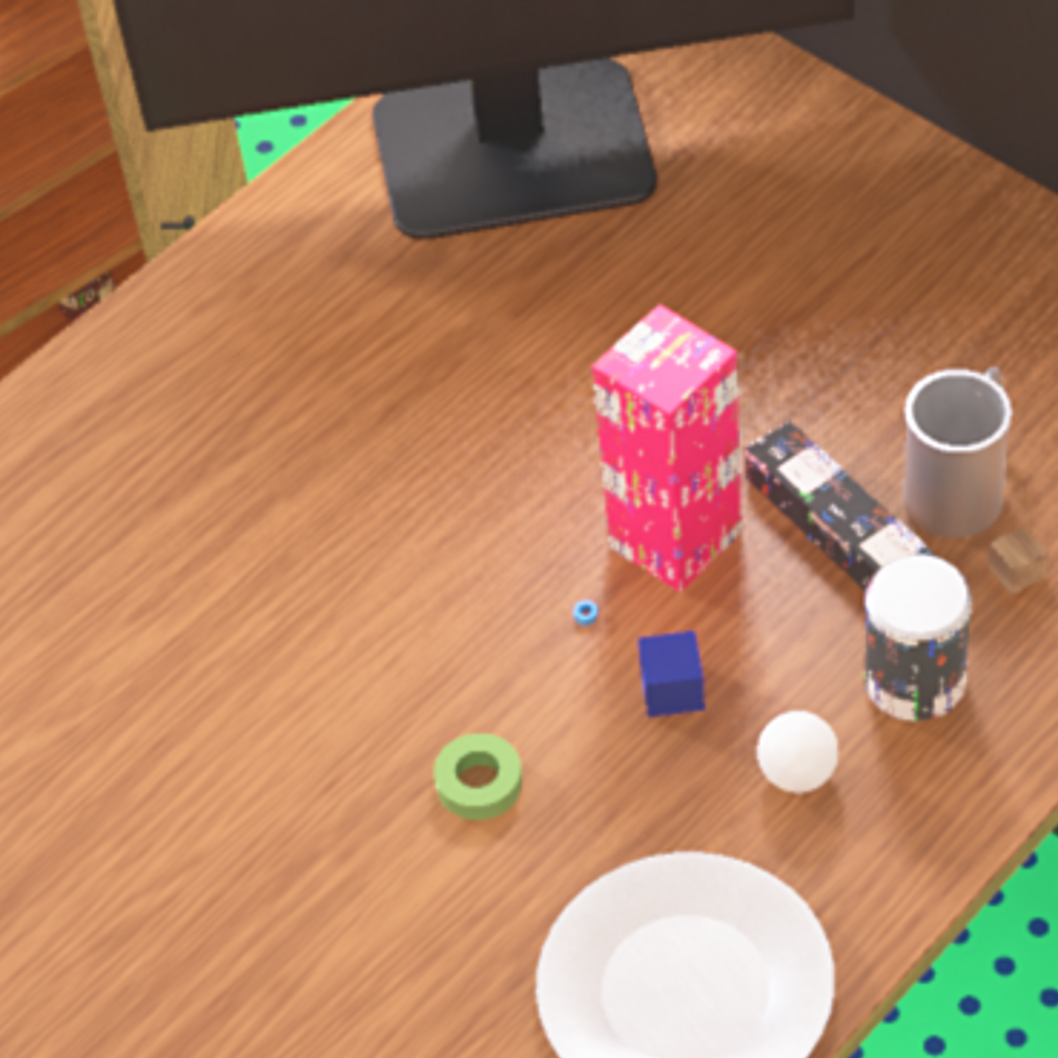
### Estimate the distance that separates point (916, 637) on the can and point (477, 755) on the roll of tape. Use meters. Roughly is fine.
roughly 0.3 metres

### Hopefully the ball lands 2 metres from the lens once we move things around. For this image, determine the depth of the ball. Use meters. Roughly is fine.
roughly 2.1 metres

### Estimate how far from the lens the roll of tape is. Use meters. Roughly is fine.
roughly 2.2 metres

